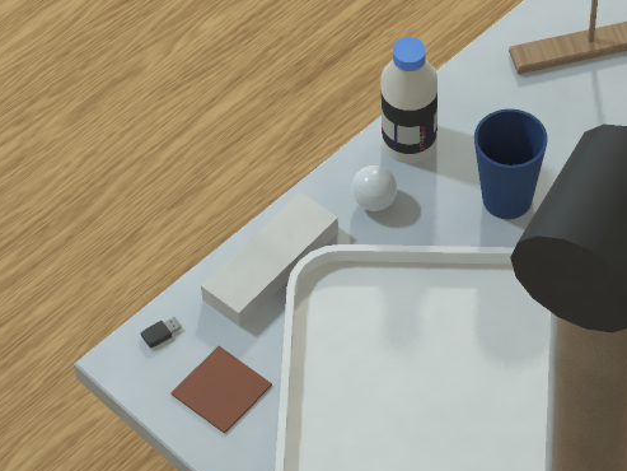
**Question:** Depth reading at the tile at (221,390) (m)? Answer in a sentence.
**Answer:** Seen from the camera, the tile at (221,390) lies at a depth of 2.13 m.

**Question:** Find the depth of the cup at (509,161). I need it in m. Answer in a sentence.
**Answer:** The camera is separated from the cup at (509,161) by 2.23 m.

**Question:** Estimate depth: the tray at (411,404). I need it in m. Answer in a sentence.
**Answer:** In camera coordinates, the tray at (411,404) has a depth of 2.11 m.

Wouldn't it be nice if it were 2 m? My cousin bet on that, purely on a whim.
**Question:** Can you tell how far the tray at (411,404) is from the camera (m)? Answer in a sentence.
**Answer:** Seen from the camera, the tray at (411,404) lies at a depth of 2.11 m.

